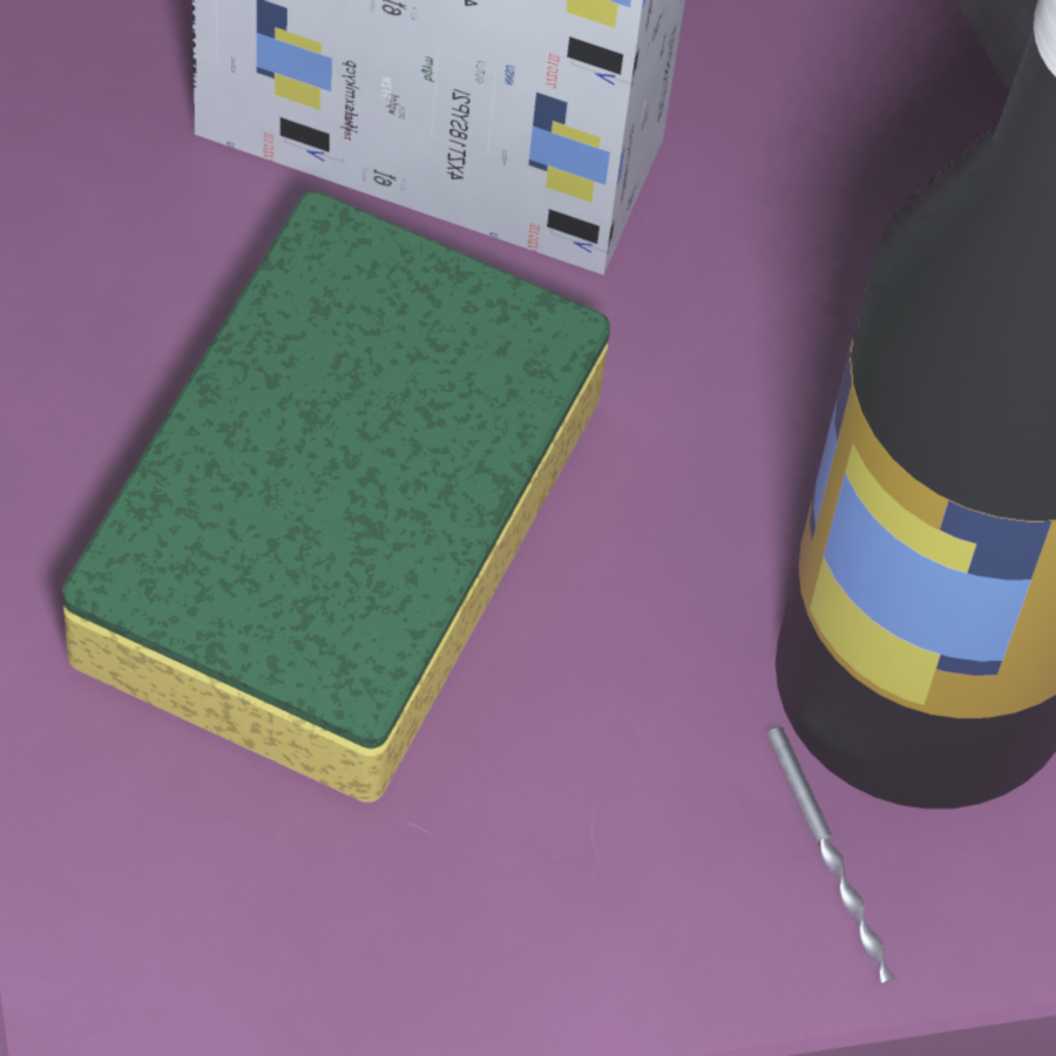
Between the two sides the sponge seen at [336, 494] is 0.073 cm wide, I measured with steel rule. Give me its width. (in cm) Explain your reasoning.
0.073 cm can't be right, so I'll go by the picture.
Distance ≈ 79.6 cm
Opposite edges: (176, 401), (500, 580)
Size in pixels = √((500 - 176)² + (580 - 401)²) = 370 px
Focal length ≈ 4040 px
True size = distance · size in pixels / focal length = 79.6 · 370 / 4040 = 7.3 cm
